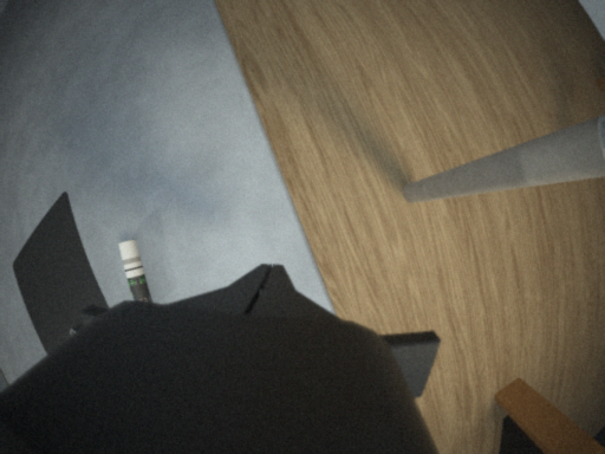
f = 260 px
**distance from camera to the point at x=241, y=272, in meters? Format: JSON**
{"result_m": 0.207}

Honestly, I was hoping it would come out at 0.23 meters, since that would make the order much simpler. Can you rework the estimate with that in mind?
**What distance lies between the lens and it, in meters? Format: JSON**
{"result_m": 0.207}

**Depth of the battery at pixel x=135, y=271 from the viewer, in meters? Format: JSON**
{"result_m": 0.195}

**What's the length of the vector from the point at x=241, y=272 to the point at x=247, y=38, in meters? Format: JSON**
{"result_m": 1.363}

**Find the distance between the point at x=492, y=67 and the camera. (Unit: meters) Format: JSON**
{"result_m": 1.02}

